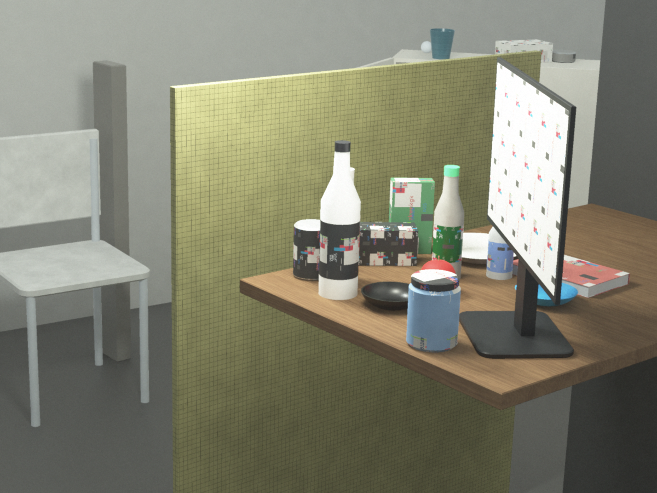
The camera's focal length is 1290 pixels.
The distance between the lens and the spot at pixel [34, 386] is 13.2 feet.
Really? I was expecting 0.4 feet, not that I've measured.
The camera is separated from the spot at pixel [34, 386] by 13.2 feet.
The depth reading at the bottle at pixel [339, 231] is 8 feet.
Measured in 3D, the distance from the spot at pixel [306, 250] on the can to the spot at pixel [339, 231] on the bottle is 0.5 feet.
